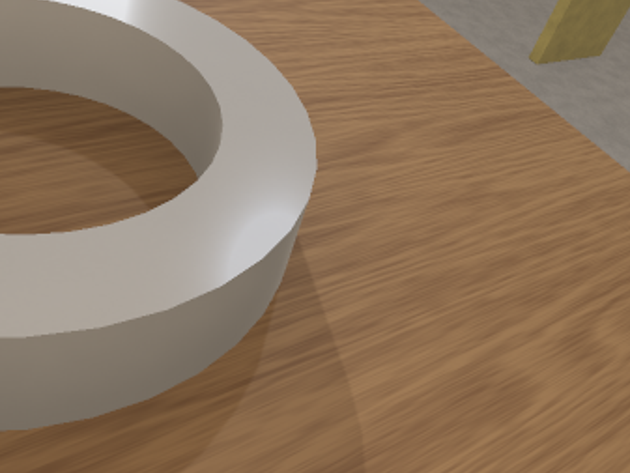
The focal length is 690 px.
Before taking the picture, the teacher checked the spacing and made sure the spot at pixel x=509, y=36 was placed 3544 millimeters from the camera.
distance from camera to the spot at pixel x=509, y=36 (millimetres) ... 3544
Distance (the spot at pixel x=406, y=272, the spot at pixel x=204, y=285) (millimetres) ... 87
